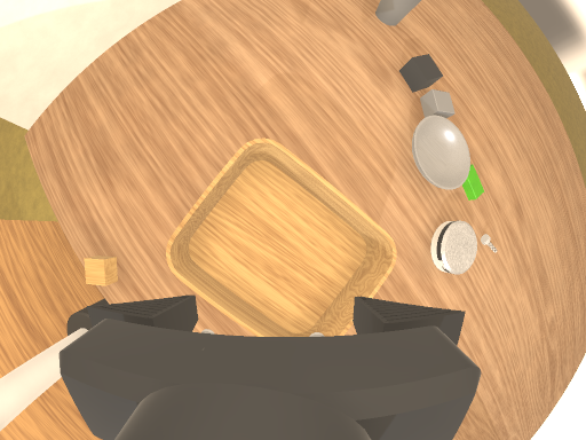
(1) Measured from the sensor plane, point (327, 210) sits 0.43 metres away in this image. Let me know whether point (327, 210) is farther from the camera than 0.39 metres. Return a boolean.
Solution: true
